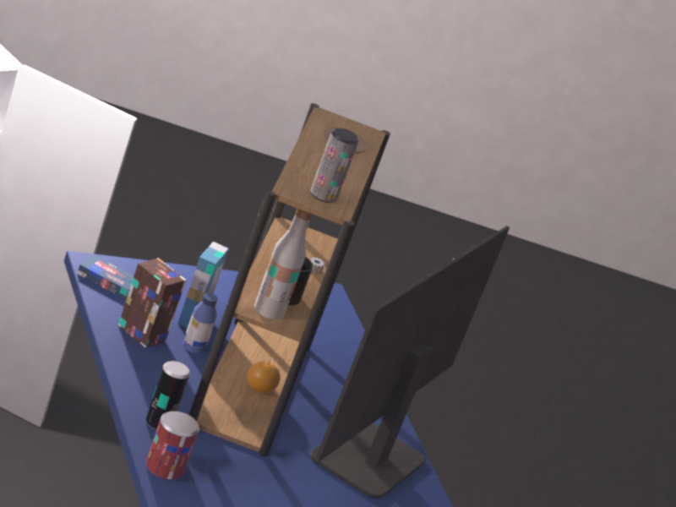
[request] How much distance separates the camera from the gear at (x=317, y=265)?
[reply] 4.13 m
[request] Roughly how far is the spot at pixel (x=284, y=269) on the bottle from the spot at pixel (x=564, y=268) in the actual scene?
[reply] 3.33 m
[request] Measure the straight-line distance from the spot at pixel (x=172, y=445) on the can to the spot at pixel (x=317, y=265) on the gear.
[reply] 0.52 m
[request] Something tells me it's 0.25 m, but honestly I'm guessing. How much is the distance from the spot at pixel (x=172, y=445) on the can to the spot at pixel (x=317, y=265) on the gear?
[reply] 0.52 m
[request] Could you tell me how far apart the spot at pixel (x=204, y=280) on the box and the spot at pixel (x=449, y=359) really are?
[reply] 0.53 m
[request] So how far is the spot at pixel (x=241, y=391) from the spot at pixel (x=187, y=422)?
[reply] 0.34 m
